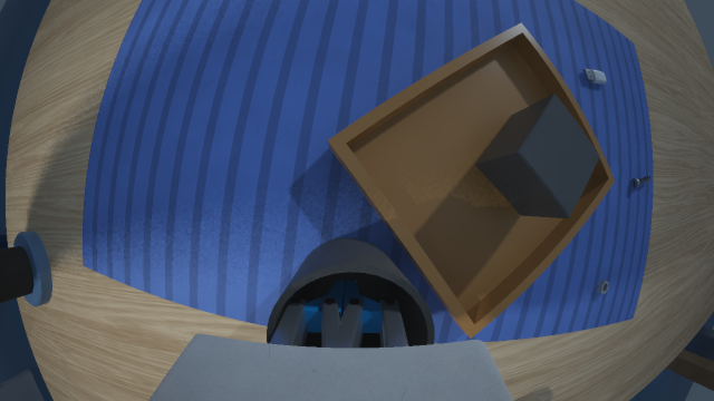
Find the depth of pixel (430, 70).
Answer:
around 18.6 centimeters
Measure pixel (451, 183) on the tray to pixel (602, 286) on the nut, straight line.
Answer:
around 20.2 centimeters
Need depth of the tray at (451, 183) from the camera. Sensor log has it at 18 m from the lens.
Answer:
That 18 m doesn't fit this picture. I'd estimate 18.2 centimeters.
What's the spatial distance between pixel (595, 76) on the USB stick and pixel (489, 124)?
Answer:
around 15.9 centimeters
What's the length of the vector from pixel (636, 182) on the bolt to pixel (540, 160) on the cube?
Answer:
around 20.7 centimeters
